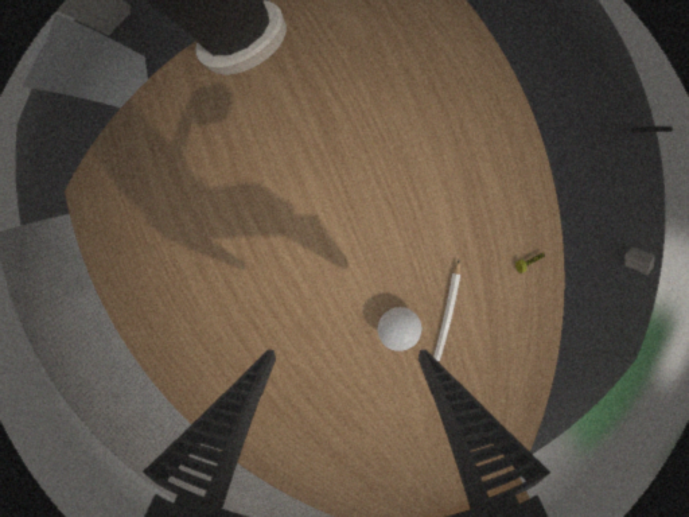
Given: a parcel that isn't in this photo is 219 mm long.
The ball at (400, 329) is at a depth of 184 mm.
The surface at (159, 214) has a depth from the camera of 193 mm.
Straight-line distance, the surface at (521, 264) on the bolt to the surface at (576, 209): 1703 mm.
